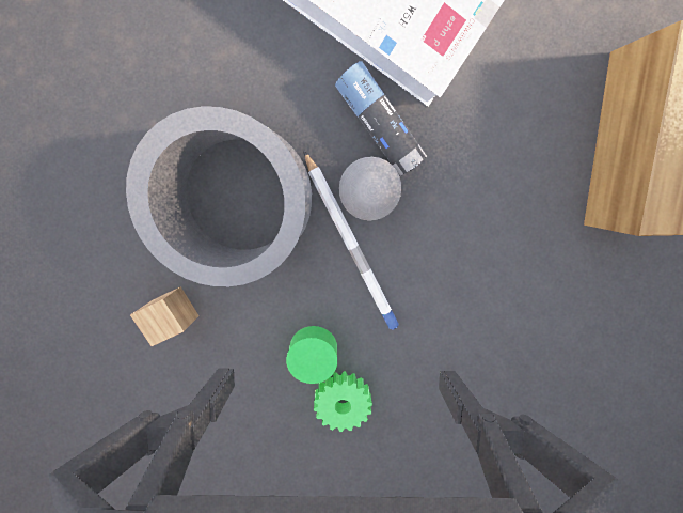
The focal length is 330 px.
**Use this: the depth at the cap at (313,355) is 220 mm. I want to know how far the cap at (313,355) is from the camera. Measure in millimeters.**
According to the information above, 220 mm.

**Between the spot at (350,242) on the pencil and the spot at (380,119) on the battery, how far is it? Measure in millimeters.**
I get 75 mm.

